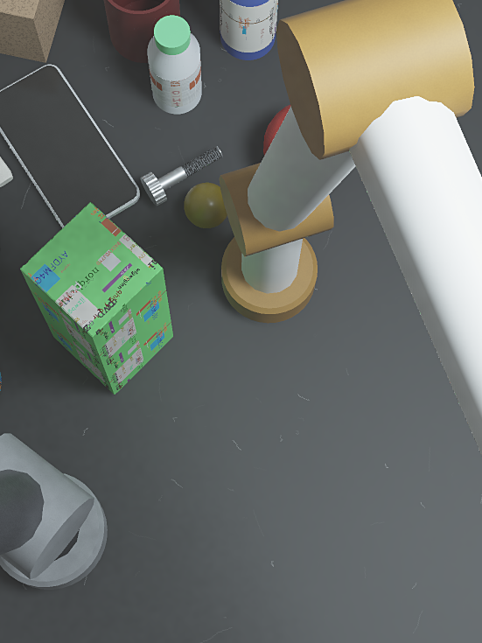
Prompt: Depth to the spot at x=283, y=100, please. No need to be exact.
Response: roughly 1.16m

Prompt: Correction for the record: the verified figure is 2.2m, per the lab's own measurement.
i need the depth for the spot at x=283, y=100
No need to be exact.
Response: 2.2m

